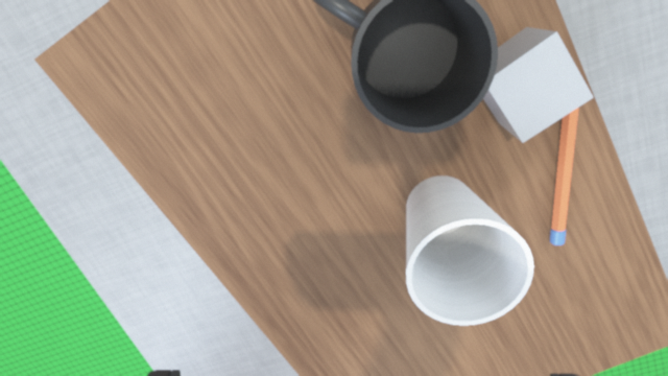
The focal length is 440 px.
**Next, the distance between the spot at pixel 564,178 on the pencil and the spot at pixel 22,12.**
15.3 in

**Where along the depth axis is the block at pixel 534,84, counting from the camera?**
10.1 in

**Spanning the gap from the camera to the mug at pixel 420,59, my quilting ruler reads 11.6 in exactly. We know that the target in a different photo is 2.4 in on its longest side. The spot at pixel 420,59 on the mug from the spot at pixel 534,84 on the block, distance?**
2.9 in

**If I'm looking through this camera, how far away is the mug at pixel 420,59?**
11.6 in

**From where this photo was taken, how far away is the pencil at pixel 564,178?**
12.5 in

